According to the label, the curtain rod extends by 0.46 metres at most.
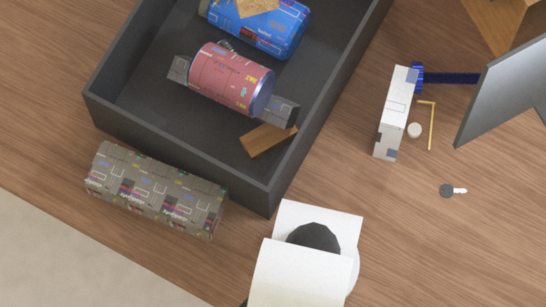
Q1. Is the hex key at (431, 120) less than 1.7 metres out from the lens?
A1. no

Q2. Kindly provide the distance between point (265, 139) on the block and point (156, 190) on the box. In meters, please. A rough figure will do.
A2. 0.2

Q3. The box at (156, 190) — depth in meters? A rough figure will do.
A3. 2.2

